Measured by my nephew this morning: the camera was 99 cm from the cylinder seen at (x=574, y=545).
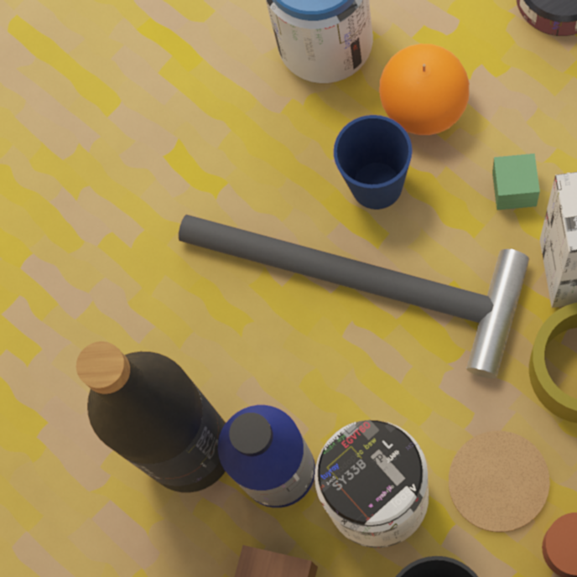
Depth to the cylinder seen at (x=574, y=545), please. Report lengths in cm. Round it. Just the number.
99
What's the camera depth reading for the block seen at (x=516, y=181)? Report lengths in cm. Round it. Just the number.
107
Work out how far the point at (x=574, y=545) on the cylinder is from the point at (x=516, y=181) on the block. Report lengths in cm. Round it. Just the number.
30
